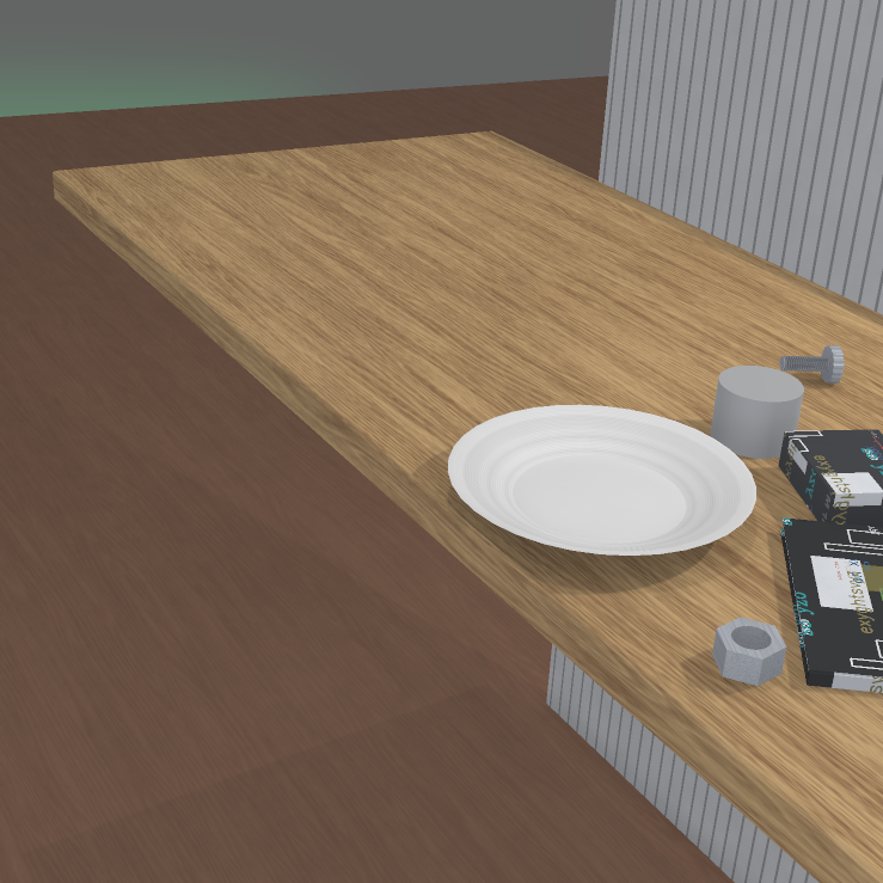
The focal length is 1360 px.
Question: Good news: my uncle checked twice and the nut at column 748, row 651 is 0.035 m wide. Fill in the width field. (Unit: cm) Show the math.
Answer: Physical size = 3.5 cm (your figure)
No estimate is needed, so the answer is 3.5 cm.
